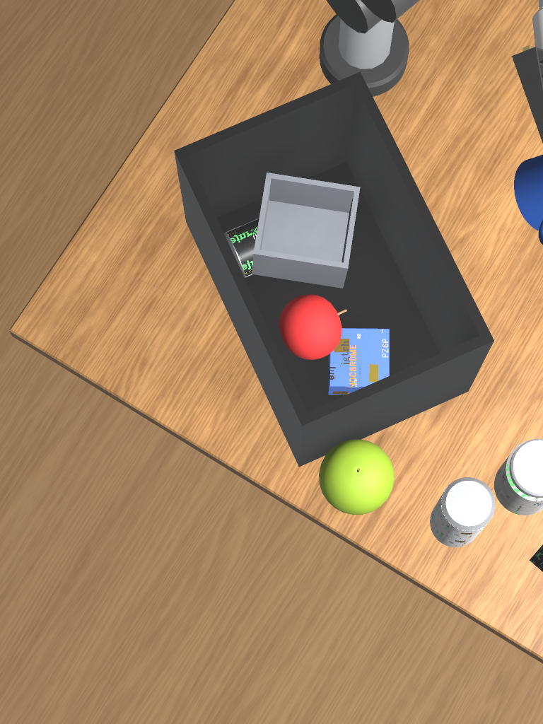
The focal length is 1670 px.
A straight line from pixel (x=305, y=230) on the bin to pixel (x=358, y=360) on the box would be 0.5 ft long.
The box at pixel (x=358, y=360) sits 5.8 ft from the camera.
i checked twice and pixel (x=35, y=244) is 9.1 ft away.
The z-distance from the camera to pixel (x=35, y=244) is 9.1 ft.
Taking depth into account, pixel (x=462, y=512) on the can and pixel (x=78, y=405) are 3.9 ft apart.
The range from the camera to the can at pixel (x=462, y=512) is 5.3 ft.
